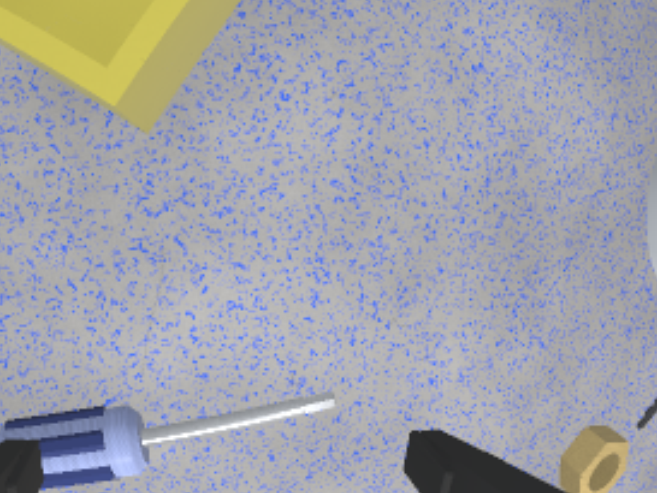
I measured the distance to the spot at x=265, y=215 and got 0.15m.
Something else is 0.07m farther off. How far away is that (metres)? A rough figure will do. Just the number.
0.22
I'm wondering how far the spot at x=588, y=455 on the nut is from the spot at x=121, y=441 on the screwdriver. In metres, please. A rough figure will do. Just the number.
0.19
